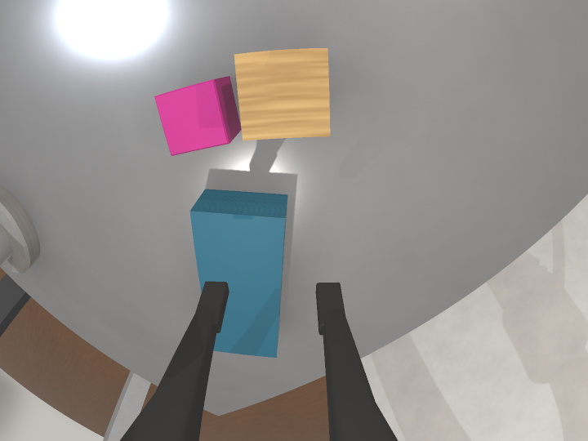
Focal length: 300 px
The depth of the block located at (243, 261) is 0.169 m.
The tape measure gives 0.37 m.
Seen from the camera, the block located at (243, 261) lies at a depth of 0.37 m.
